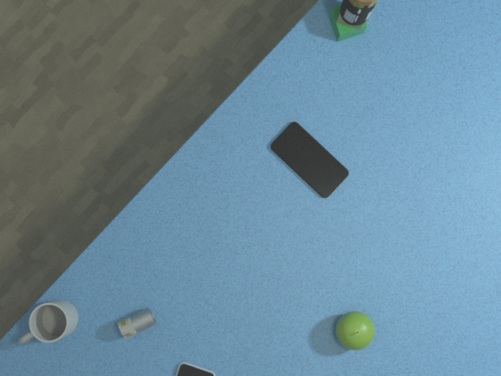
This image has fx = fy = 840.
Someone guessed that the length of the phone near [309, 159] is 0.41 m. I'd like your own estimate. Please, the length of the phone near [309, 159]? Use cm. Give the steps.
Depth ≈ 153.4 cm
Edge pixels: (281, 133), (337, 186)
Size in the image = √((337 − 281)² + (186 − 133)²) = 77 px
Real size = depth × size in the image ÷ focal length = 153.4 × 77 ÷ 840 = 14.1 cm
